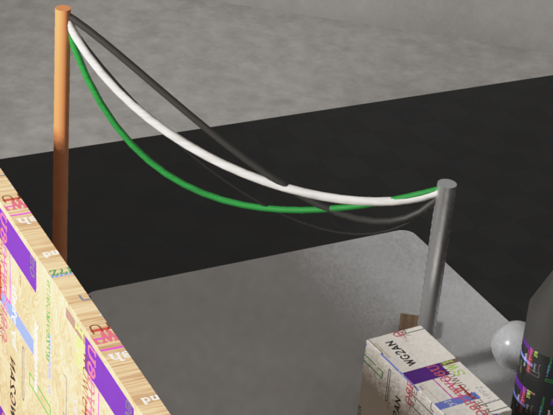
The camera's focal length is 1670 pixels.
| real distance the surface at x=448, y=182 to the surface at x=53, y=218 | 0.44 meters |
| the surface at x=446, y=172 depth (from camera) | 2.31 meters |
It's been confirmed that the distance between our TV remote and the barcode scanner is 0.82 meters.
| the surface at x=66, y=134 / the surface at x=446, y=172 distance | 0.7 meters |
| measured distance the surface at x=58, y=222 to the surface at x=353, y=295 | 0.38 meters |
